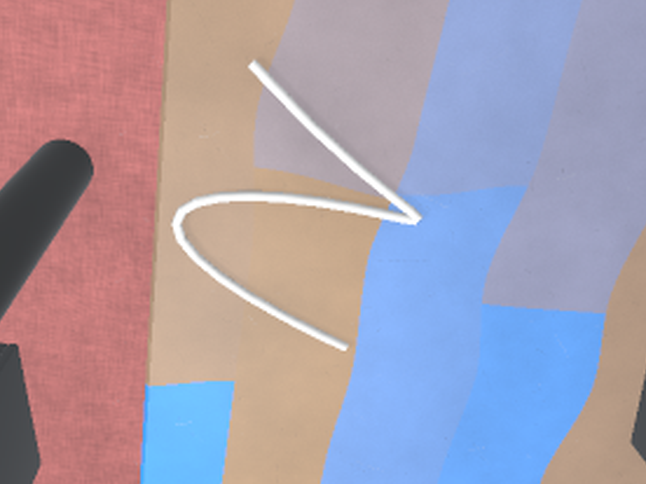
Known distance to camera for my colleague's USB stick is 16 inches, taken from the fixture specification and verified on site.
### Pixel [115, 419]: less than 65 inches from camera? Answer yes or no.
Yes.

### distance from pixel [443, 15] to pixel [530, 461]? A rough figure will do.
9 inches.

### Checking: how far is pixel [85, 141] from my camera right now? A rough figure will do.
39 inches.

